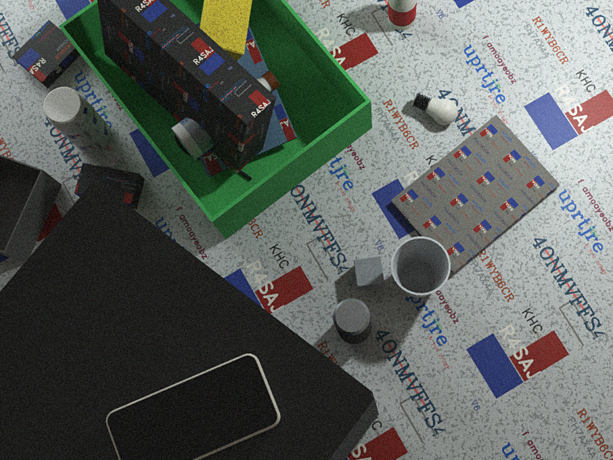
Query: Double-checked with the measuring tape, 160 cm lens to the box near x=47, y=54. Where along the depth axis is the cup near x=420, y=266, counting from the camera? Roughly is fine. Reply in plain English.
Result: It's 154 cm away.
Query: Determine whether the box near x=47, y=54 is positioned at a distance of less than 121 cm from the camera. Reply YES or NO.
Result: NO
